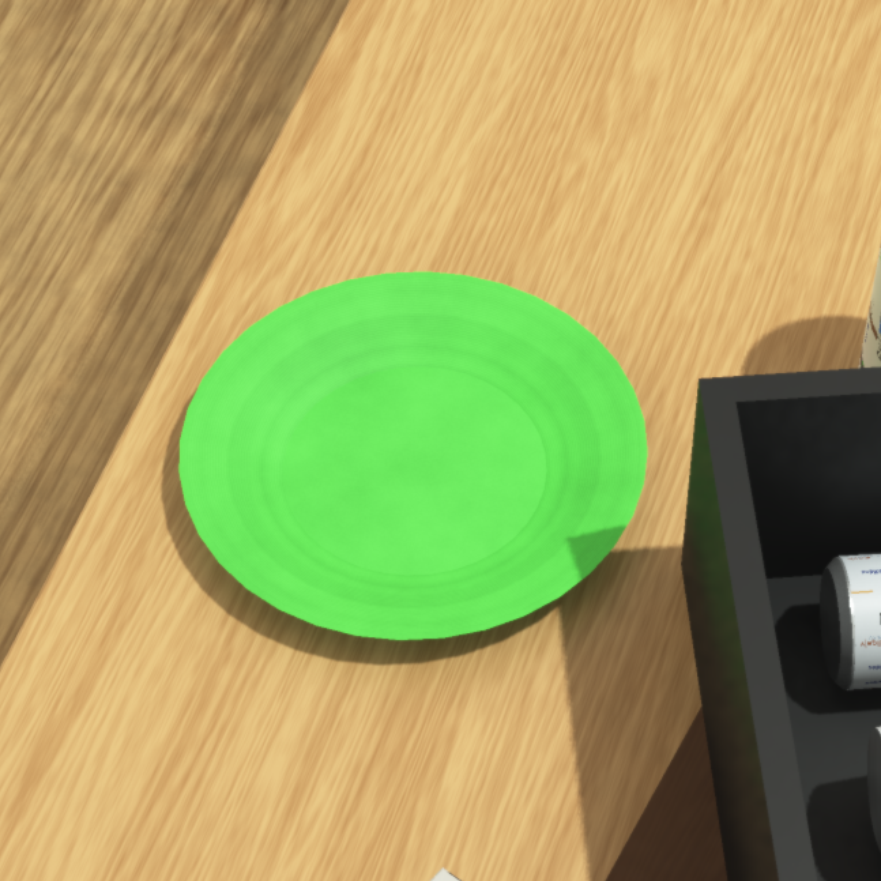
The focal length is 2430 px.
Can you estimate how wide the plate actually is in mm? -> 197 mm
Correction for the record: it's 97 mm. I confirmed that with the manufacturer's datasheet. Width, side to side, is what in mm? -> 97 mm
